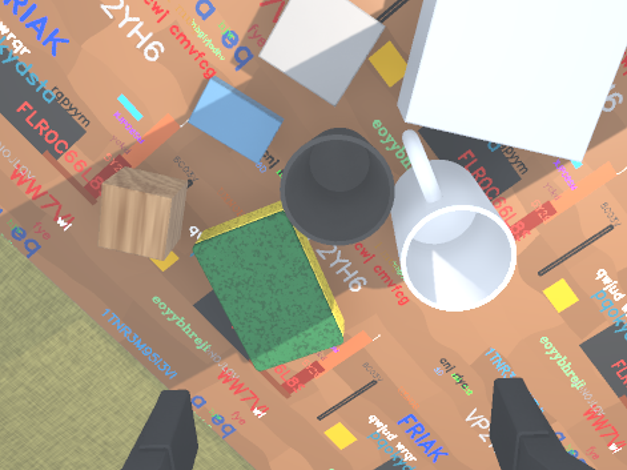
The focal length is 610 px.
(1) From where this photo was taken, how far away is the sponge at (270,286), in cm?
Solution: 44.1 cm
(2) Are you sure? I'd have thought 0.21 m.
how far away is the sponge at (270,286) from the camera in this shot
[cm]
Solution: 44.1 cm
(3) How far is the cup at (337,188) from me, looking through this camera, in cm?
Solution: 44.3 cm
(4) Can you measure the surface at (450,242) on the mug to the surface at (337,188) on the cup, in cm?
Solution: 9.4 cm
